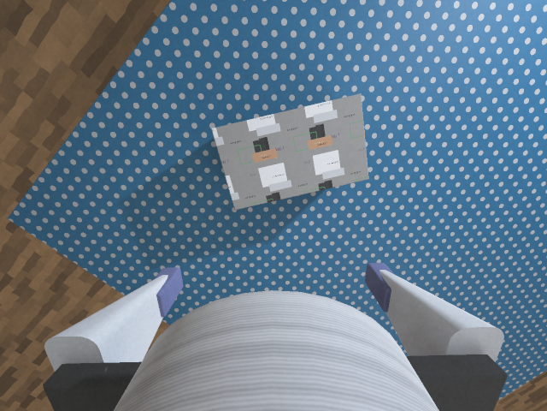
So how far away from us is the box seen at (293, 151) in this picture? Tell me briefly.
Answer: I'd estimate 261 mm.
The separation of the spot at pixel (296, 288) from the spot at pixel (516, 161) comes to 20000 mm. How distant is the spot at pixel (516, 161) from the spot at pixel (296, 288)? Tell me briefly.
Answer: It looks closer to 436 mm, so I'd double-check that 20000 mm.
